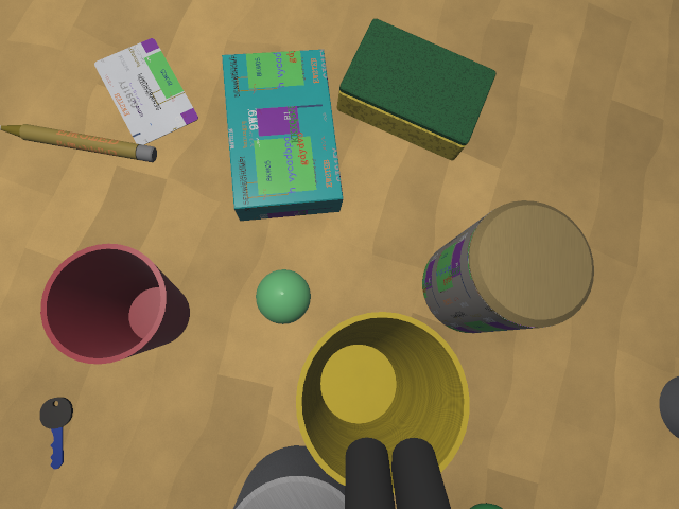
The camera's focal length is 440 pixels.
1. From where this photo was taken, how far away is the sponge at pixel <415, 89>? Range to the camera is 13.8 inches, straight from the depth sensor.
13.8 inches.
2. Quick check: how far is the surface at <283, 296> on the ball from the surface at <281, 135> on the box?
4.9 inches.
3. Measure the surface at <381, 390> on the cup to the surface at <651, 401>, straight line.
8.5 inches.
